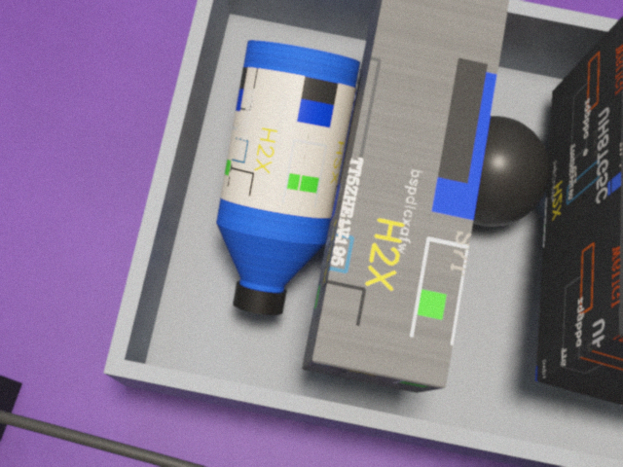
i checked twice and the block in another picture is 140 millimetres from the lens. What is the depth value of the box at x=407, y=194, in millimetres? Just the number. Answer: 476
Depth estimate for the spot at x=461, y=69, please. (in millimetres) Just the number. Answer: 492
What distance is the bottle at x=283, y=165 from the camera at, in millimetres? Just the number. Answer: 511
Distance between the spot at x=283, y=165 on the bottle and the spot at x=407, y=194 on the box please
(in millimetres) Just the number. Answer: 74
